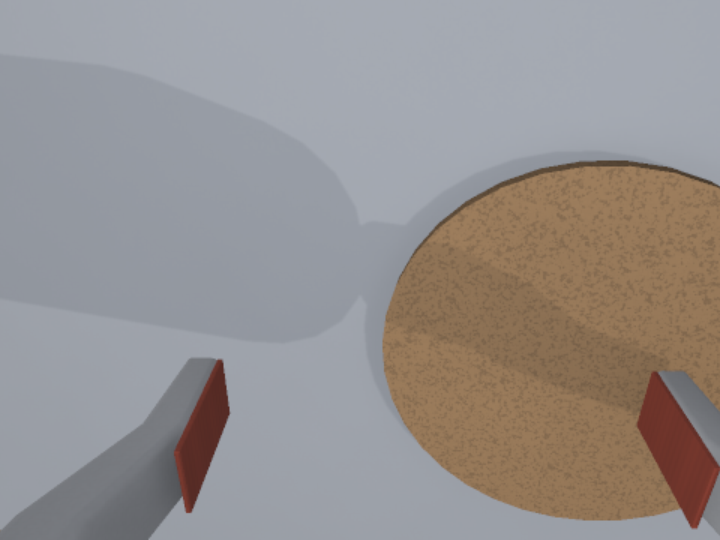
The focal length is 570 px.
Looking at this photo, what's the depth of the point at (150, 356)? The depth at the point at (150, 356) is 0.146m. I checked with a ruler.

0.146m.

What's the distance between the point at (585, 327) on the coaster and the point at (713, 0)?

0.06m.

